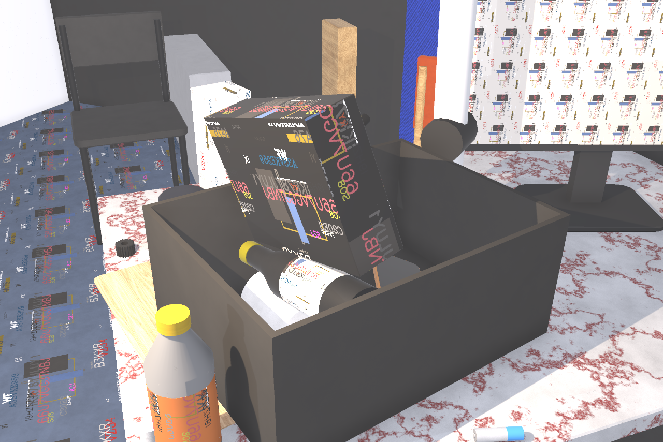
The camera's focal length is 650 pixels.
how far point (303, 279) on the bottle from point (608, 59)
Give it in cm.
64.6 cm.
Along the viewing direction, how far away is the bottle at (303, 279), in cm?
69.3 cm.
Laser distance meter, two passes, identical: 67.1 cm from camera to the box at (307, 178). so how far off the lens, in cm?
67.1 cm.
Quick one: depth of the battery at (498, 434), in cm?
72 cm.
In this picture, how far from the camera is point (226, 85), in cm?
118.6 cm.
